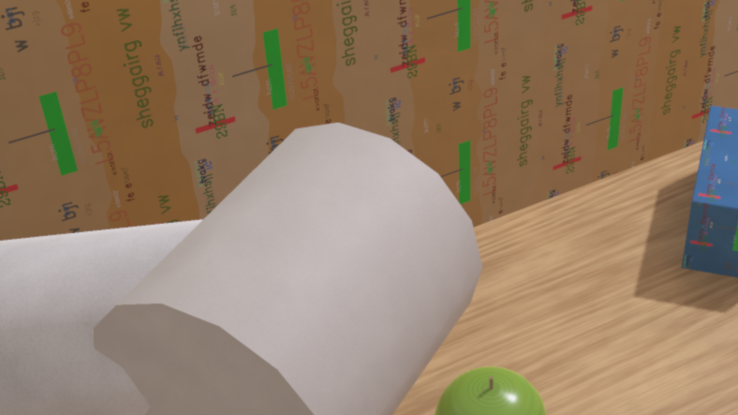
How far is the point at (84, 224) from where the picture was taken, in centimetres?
120.1

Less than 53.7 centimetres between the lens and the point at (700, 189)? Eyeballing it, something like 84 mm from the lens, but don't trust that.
no

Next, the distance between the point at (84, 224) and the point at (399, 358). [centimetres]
84.1

